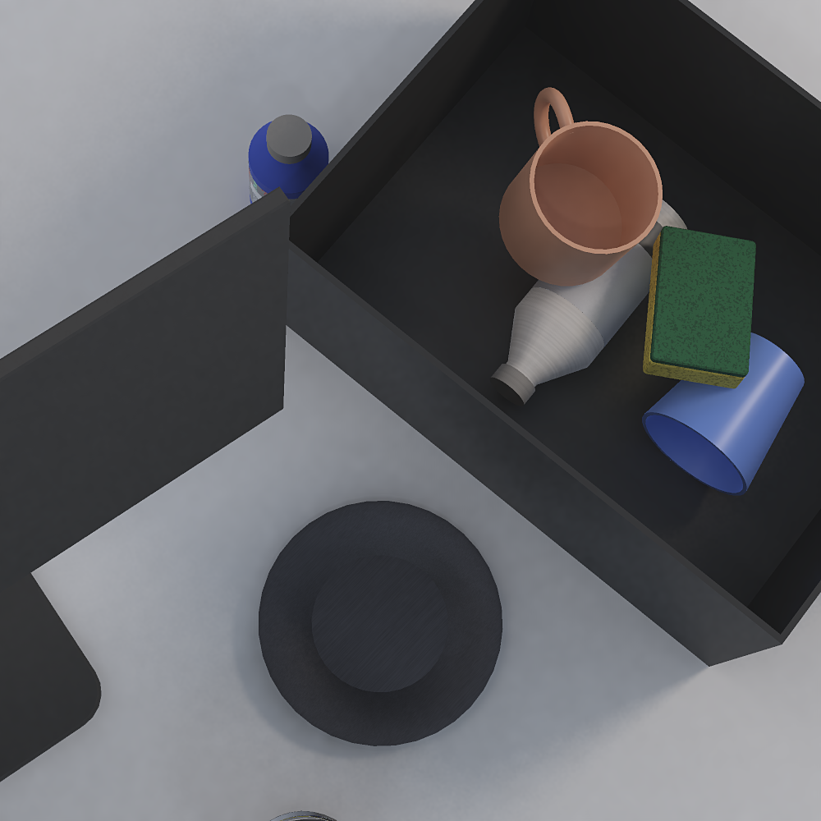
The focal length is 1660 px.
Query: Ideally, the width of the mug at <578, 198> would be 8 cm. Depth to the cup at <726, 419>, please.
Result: Roughly 111 cm.
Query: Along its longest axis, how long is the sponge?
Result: 10 cm end to end.
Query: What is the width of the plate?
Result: Roughly 17 cm.
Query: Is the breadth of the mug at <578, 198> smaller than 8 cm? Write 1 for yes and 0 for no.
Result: 0
